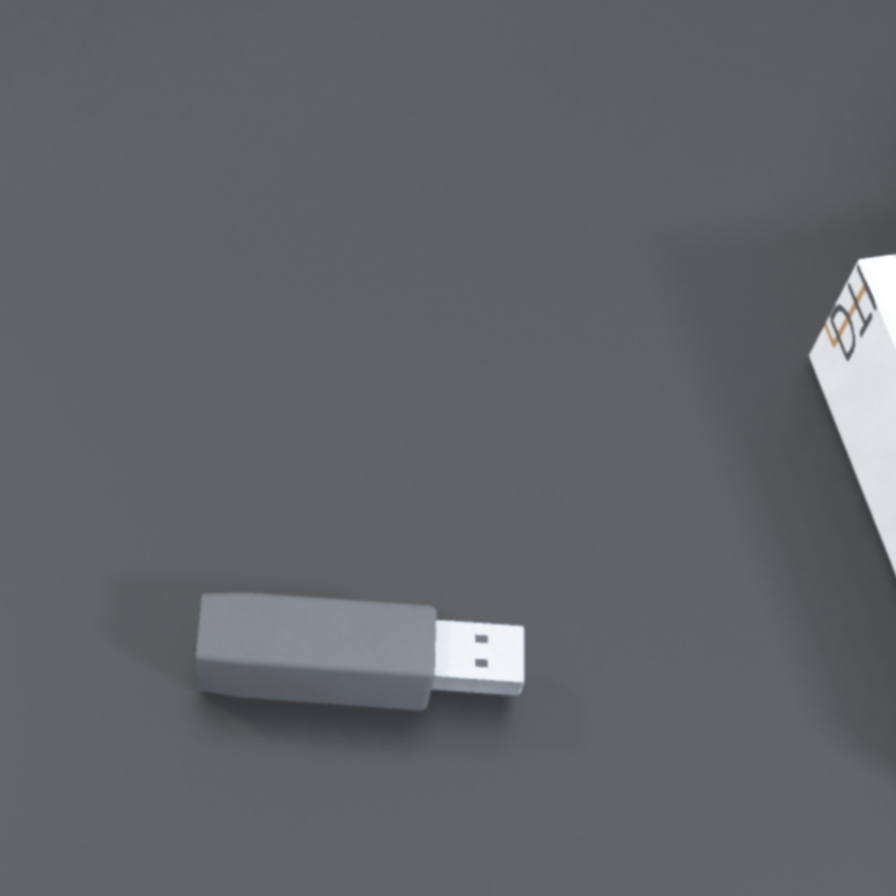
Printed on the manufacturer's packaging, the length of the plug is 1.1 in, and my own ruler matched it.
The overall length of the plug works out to 1.1 in.
